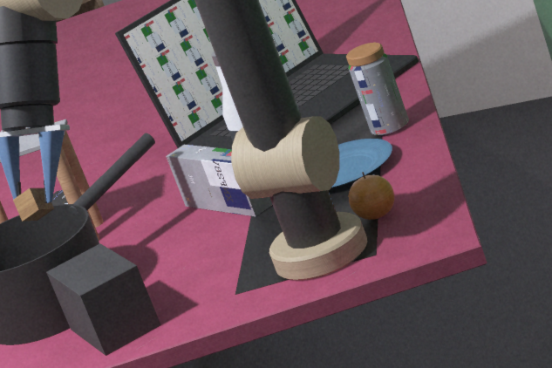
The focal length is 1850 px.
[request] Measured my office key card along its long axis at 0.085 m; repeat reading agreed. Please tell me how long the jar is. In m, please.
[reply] 0.14
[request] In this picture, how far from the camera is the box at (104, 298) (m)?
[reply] 2.43
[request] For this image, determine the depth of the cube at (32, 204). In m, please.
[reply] 1.97
